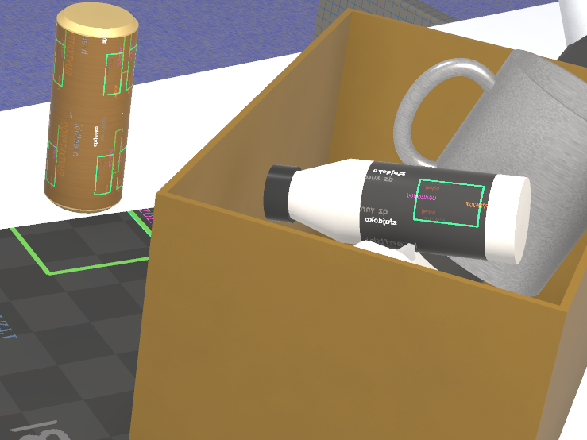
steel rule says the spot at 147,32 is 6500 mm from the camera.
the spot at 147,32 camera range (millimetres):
6500
